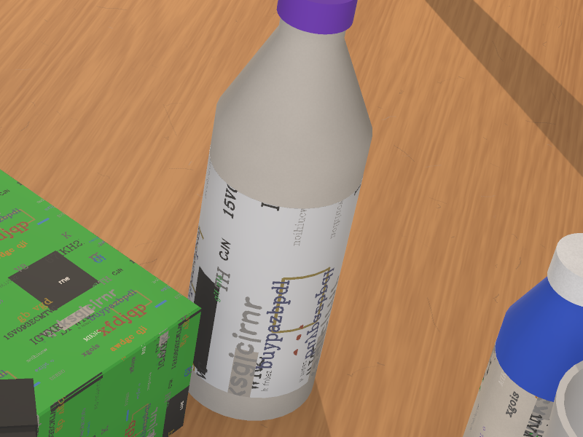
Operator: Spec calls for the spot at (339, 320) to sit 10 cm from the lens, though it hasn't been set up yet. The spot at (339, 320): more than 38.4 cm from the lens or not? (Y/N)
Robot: Y
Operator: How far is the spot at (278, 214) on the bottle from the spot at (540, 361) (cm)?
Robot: Looks like 11.9 cm.
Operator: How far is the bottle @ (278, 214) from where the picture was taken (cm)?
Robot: About 54.2 cm.
